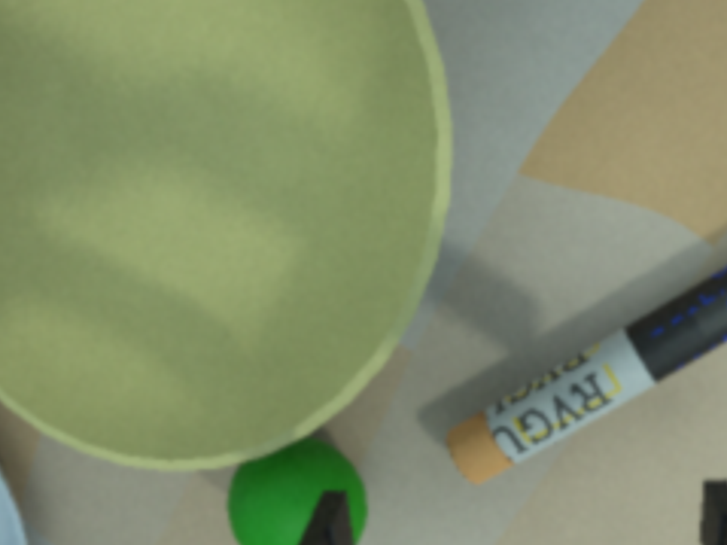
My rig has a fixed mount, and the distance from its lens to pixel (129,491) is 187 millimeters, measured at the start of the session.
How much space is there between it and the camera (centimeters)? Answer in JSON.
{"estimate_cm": 18.7}

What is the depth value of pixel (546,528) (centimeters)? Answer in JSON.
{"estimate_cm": 16.6}

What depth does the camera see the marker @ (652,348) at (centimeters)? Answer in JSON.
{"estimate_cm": 13.8}

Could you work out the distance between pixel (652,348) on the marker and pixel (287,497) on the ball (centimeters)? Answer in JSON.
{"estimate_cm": 7.7}

